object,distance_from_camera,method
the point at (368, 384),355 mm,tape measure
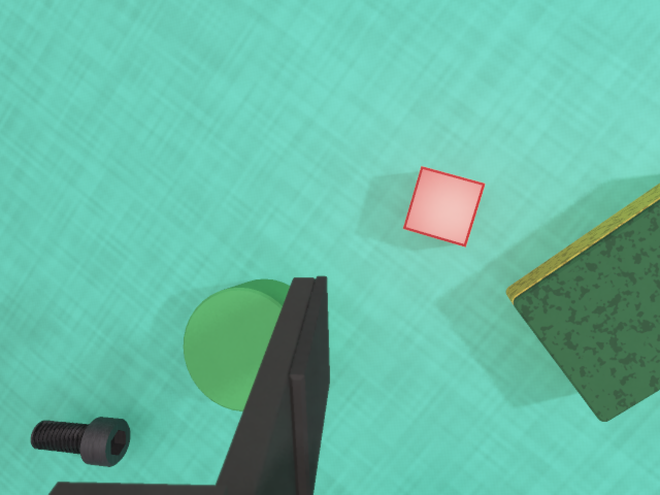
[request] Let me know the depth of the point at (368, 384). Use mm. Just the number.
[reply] 355
